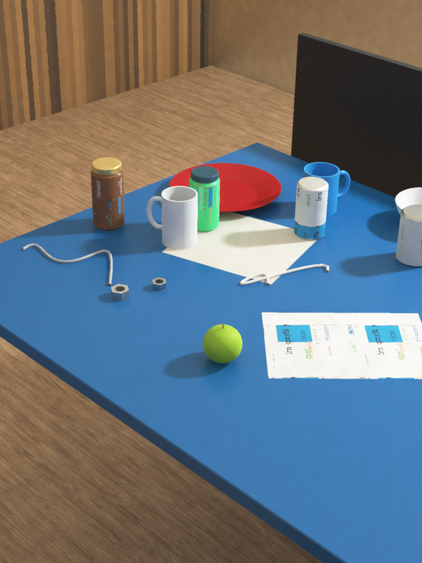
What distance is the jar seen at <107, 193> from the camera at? 2.18 metres from the camera.
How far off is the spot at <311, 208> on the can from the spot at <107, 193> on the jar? 0.43 metres or so.
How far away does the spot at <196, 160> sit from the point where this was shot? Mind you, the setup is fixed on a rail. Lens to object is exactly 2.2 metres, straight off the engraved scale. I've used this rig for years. 2.2 metres.
